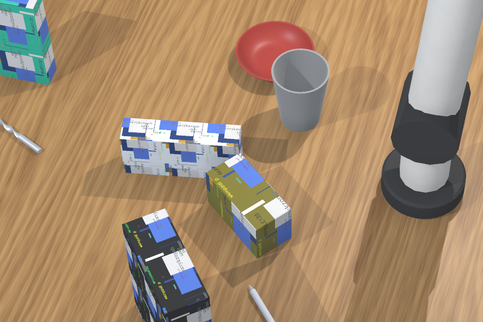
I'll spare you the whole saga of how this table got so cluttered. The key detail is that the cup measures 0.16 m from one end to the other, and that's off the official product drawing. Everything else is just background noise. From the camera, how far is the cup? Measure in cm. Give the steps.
Physical size = 16.0 cm, as given
Edge pixels: (296, 49), (312, 128)
Size in the image = sqrt((312 - 296)^2 + (128 - 49)^2) = 81 px
Focal length ≈ 1480 px
Depth = focal length * physical size / size in the image = 1480 * 16.0 / 81 = 292.3 cm
